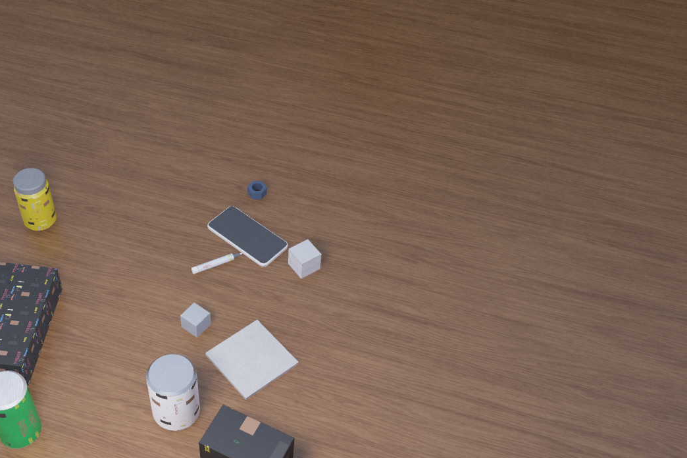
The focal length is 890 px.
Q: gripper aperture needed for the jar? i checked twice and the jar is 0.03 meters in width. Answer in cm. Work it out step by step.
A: Actual span = 3.0 cm (given)
There's nothing to calculate: the width is 3.0 cm.
